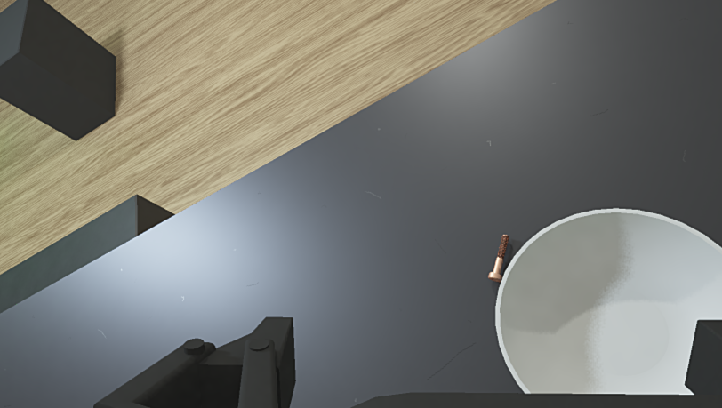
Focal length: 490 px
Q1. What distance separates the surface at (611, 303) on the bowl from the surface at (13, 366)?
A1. 70.8 centimeters

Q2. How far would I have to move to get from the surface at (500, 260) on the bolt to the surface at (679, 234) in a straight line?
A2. 12.8 centimeters

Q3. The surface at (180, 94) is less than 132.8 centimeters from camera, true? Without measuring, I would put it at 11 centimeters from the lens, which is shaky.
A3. nope

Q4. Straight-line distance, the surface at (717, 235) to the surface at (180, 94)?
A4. 217.1 centimeters

